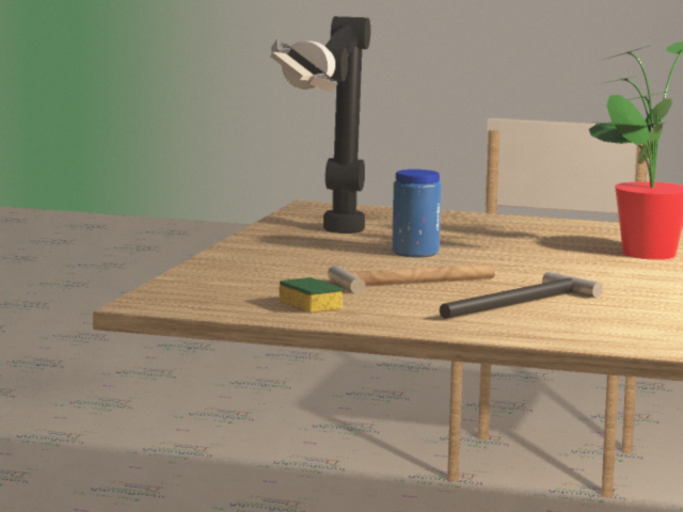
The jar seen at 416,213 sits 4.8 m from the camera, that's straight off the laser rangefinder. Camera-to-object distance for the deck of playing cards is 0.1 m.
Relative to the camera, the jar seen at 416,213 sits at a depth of 4.8 m.
